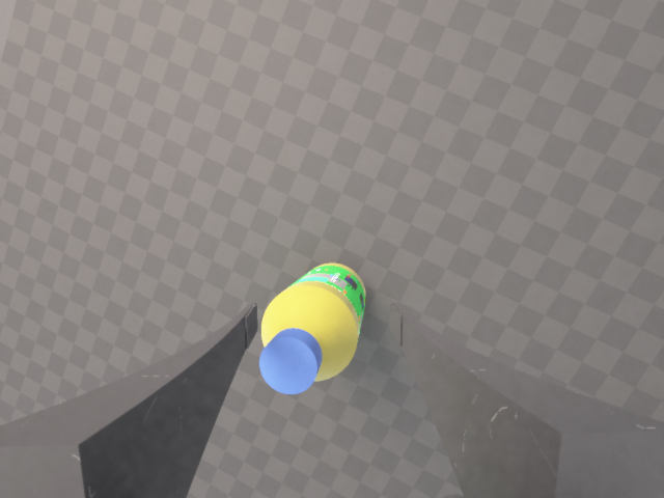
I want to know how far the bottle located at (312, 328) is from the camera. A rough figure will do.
approx. 18 cm

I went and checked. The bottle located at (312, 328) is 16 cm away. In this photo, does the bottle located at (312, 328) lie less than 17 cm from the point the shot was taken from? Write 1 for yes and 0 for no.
1

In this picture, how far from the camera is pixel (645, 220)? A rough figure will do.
approx. 23 cm

